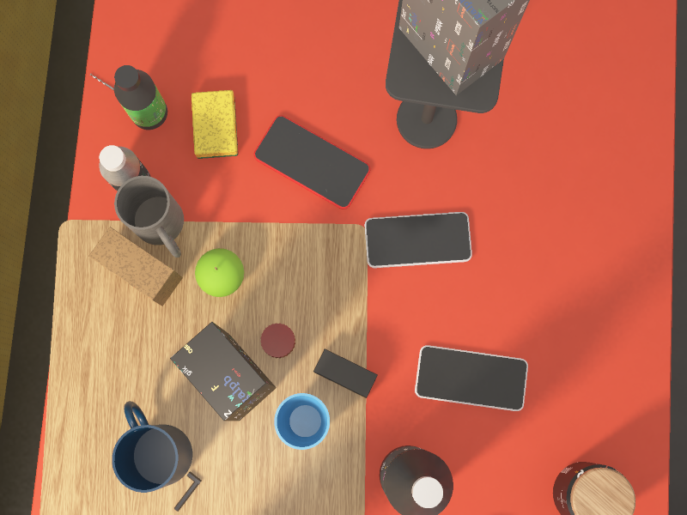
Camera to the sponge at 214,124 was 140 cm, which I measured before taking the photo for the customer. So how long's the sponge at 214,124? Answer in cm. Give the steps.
Distance from the camera ≈ 140.0 cm, as given
Edges: (212, 91), (216, 157)
Size in pixels = √((216 - 212)² + (157 - 91)²) = 66 px
Focal length ≈ 960 px
Actual size = distance from the camera · size in pixels / focal length = 140.0 · 66 / 960 = 9.6 cm
